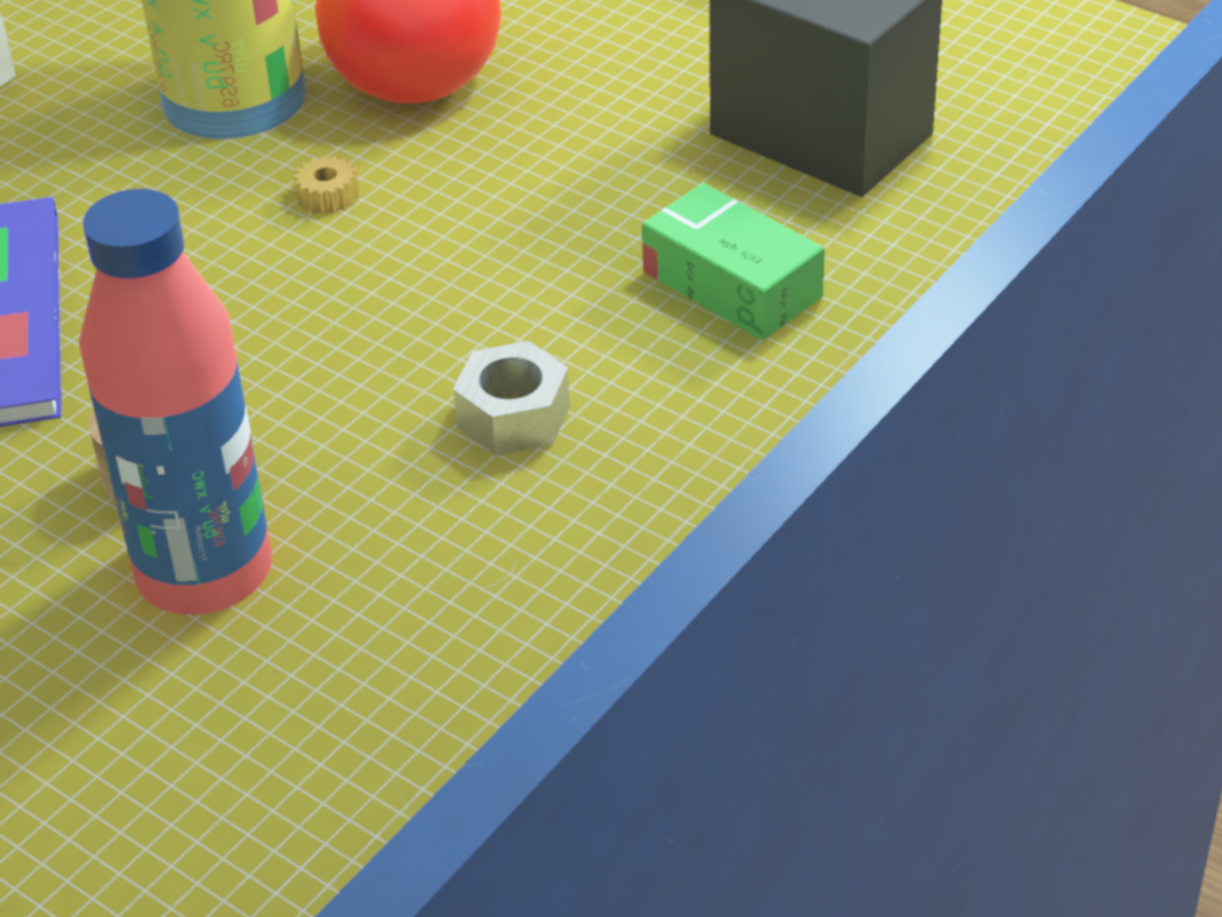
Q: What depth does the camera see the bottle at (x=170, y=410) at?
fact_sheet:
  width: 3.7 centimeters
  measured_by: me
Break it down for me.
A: True size ≈ 3.7 cm (as stated)
Endpoints: (96, 415), (241, 386)
Size in pixels = √((241 - 96)² + (415 - 386)²) = 148 px
Focal length ≈ 2290 px
Distance from the camera = focal length · true size / size in pixels = 2290 · 3.7 / 148 = 57.2 cm
